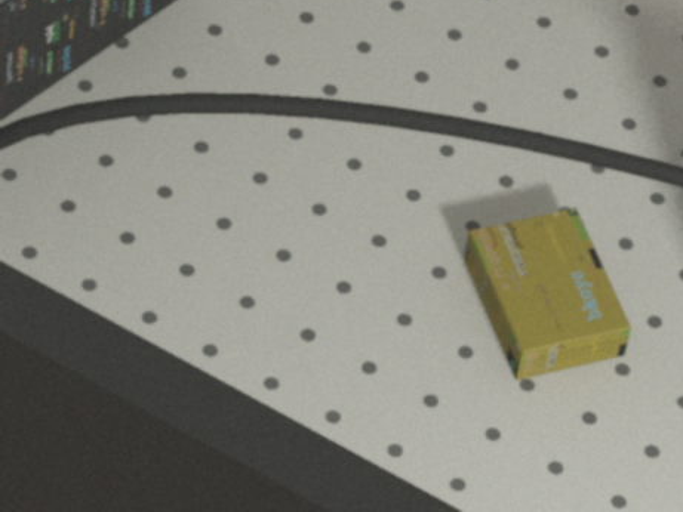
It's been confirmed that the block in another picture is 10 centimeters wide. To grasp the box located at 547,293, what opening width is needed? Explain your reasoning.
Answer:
Depth ~ 172.8 cm
Opposite edges: (488, 318), (603, 268)
Size in pixels = sqrt((603 - 488)**2 + (318 - 268)**2) = 125 px
Focal length ~ 3860 px
True size = depth * size in pixels / focal length = 172.8 * 125 / 3860 = 5.6 cm
